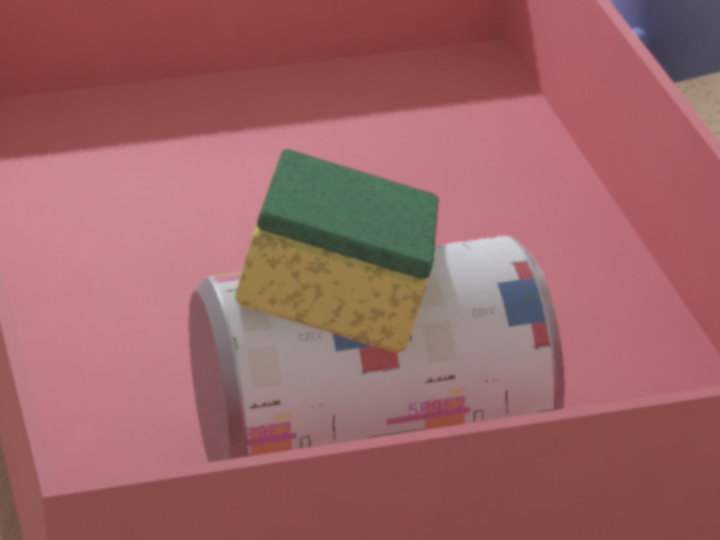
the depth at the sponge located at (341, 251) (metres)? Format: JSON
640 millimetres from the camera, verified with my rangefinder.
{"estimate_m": 0.64}
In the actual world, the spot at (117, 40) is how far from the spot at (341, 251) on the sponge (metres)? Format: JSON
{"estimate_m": 0.262}
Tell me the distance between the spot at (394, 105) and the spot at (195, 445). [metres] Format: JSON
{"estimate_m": 0.212}
